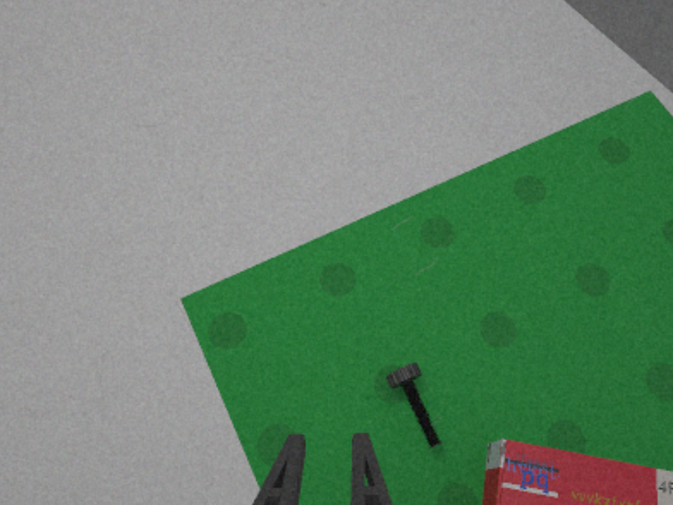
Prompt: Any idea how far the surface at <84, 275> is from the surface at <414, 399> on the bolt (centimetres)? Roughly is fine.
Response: The distance is about 13 cm.

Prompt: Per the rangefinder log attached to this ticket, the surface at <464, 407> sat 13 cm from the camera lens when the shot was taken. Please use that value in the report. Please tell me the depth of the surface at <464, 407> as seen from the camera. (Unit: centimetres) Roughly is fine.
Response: It's 13 cm, as stated.

